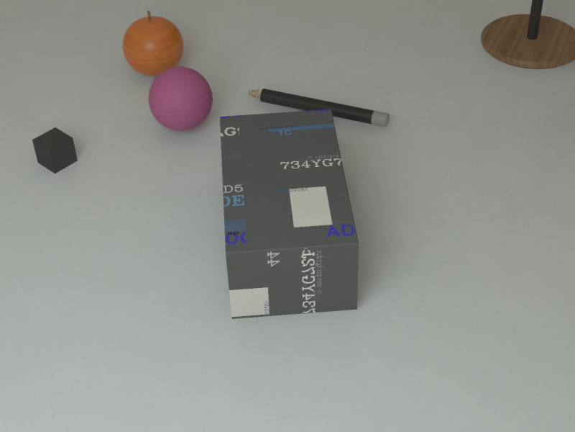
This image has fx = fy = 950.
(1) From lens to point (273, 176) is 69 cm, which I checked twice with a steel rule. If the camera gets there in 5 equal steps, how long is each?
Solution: 13.8 cm
